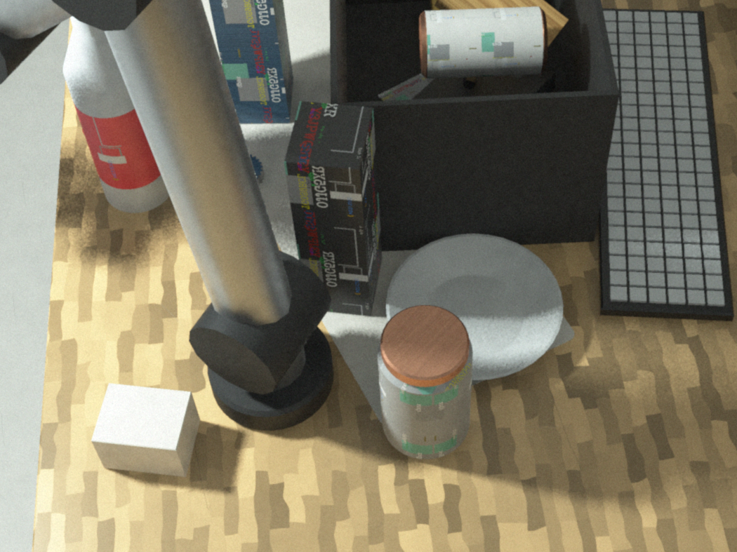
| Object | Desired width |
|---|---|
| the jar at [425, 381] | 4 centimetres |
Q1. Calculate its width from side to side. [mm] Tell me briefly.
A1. That'd be about 79 mm.

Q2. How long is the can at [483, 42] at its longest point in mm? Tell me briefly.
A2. It's 123 mm long.

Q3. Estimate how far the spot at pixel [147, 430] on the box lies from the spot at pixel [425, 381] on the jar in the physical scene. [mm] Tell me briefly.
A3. They're about 268 mm apart.

